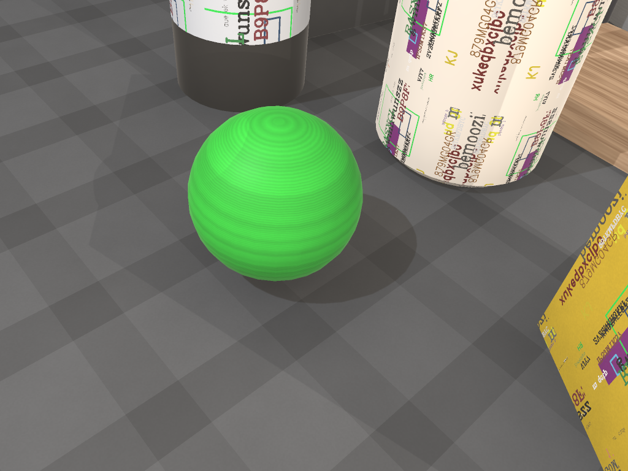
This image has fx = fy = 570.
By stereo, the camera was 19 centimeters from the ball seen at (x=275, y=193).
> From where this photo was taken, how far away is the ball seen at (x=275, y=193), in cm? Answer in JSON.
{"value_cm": 19}
